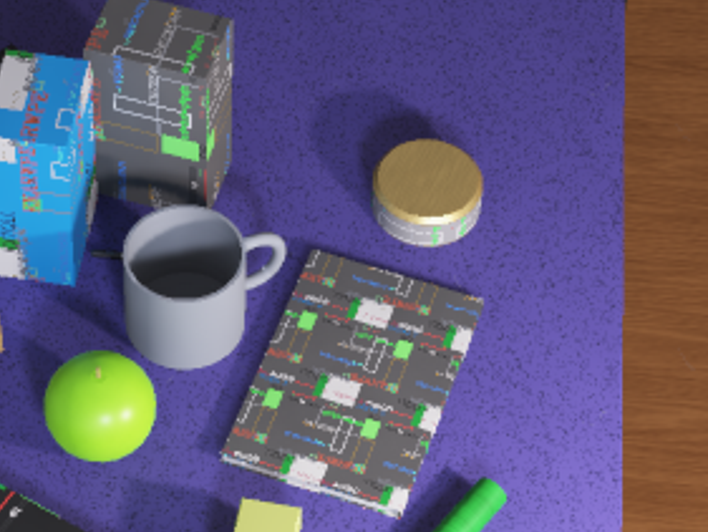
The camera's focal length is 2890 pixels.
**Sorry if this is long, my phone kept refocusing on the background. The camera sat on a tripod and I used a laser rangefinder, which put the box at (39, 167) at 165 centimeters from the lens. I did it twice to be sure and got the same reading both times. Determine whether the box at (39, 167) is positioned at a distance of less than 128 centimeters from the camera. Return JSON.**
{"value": false}

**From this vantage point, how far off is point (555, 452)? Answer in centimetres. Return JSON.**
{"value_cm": 168}

